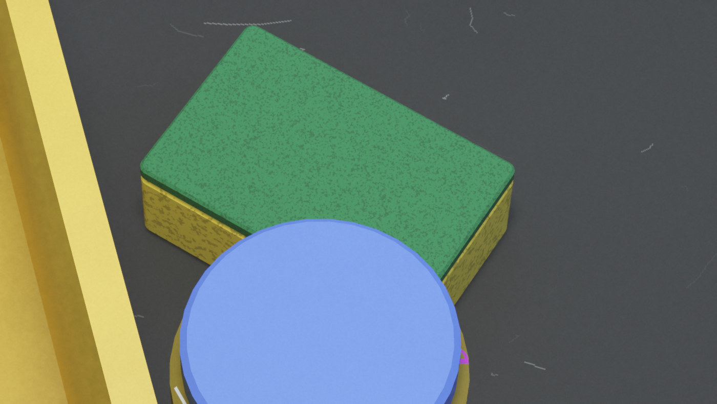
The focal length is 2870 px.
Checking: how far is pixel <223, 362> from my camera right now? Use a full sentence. The camera sees pixel <223, 362> at a depth of 31 inches.
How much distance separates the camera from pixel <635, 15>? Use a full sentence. Measured from the camera, pixel <635, 15> is 40.4 inches away.
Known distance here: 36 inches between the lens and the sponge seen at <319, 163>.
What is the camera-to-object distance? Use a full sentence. In camera coordinates, the sponge seen at <319, 163> has a depth of 36 inches.
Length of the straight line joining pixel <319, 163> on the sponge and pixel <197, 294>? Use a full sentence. In the real scene, pixel <319, 163> on the sponge and pixel <197, 294> are separated by 5.9 inches, point to point.
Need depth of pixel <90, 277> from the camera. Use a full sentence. Along the camera's viewing axis, pixel <90, 277> is 27.3 inches out.
